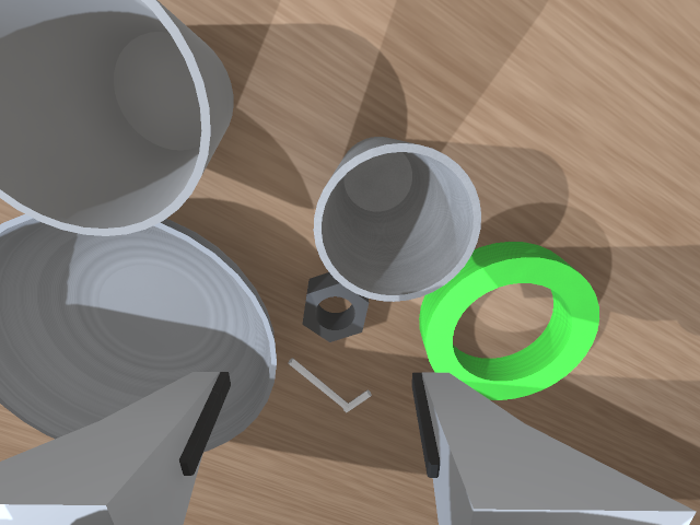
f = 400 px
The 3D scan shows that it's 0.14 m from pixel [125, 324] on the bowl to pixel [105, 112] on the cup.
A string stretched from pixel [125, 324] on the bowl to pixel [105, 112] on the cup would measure 0.14 m.
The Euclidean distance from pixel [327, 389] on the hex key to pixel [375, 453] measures 0.09 m.
